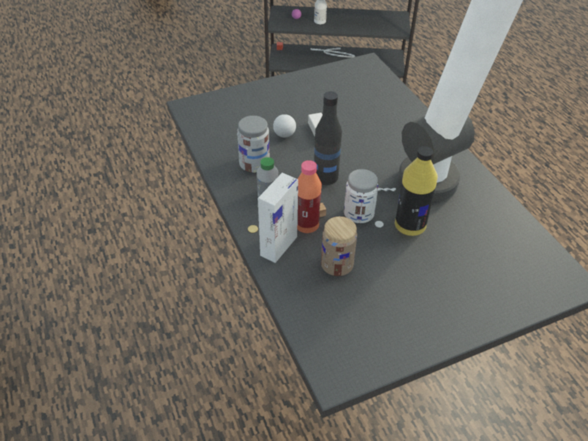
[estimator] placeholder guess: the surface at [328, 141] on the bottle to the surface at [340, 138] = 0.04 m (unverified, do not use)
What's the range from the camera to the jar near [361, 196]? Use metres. 1.33 m
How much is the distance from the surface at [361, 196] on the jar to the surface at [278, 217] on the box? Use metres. 0.2 m
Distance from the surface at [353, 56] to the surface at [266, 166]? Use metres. 1.85 m
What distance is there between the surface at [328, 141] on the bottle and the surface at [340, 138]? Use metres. 0.03 m
